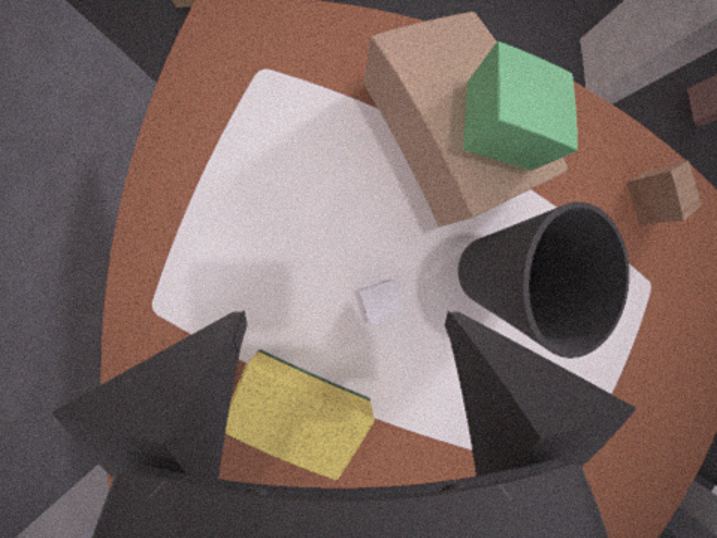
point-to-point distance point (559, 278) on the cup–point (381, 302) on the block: 12.7 cm
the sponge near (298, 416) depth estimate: 20.7 cm
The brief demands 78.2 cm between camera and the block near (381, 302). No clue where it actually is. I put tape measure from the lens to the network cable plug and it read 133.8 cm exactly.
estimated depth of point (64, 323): 35.4 cm
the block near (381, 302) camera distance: 23 cm
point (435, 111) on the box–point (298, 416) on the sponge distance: 21.5 cm
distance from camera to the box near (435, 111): 17.5 cm
